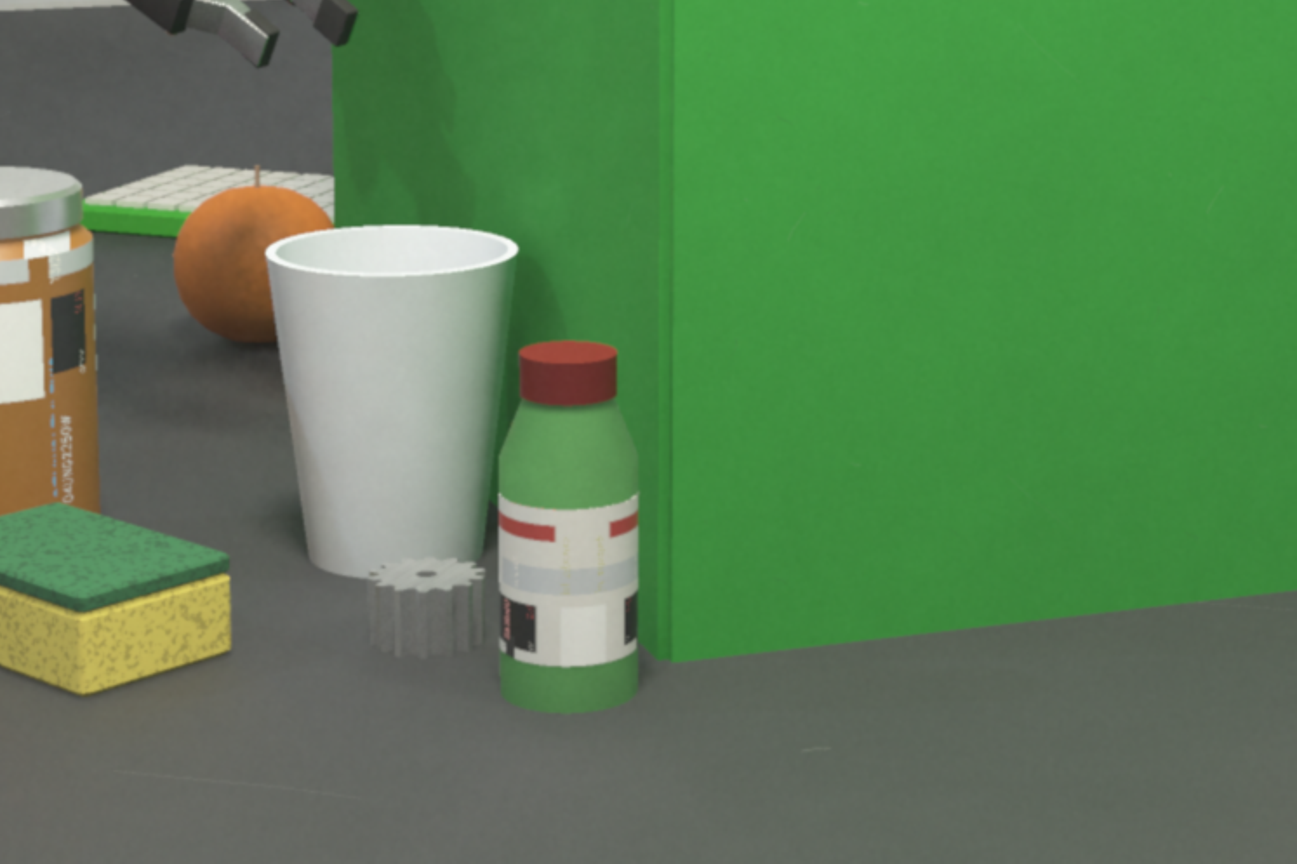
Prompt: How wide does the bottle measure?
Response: 4.2 cm

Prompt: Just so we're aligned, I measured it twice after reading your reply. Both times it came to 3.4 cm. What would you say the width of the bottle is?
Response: 3.4 cm

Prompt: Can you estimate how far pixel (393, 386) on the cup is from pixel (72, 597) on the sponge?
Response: 12.1 cm

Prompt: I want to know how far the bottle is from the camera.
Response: 76.6 cm

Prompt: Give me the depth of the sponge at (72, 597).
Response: 77.7 cm

